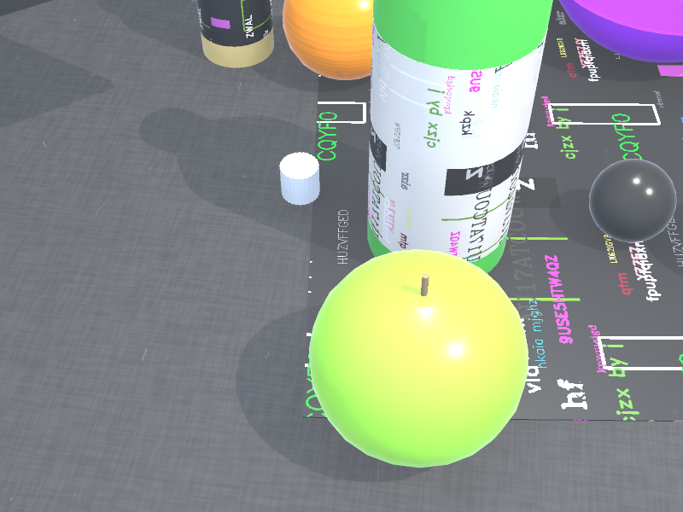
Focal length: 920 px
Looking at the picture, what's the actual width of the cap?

~0.7 inches

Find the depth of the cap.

~17.7 inches

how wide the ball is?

~1.5 inches

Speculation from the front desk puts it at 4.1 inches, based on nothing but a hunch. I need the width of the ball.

~1.5 inches

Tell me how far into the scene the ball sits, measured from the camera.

~16.5 inches

